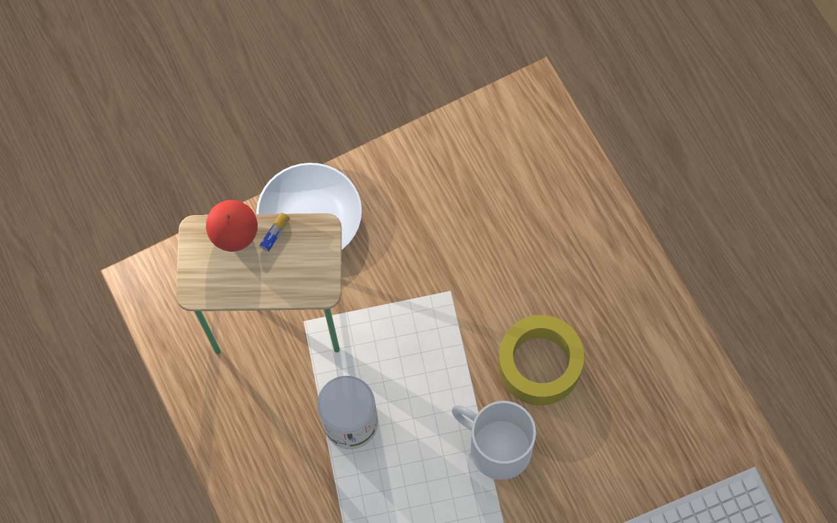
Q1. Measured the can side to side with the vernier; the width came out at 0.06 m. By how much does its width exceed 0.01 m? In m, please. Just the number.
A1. 0.05

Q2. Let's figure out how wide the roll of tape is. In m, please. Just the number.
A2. 0.09

